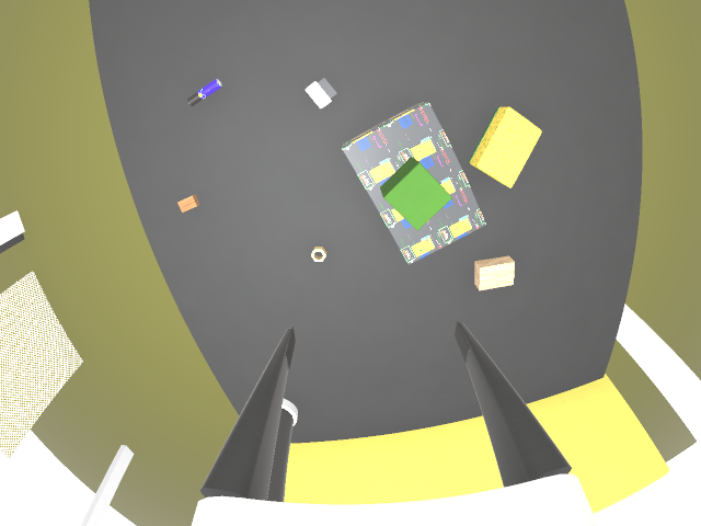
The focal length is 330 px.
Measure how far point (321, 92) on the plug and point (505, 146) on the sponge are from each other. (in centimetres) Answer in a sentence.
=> My estimate is 24.2 cm.
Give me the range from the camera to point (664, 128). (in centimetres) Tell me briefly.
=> Roughly 101.2 cm from the viewpoint.
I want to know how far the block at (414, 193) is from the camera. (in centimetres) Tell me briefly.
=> 31.8 cm from the camera.
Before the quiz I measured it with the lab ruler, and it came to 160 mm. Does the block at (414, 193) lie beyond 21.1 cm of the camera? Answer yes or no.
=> No.
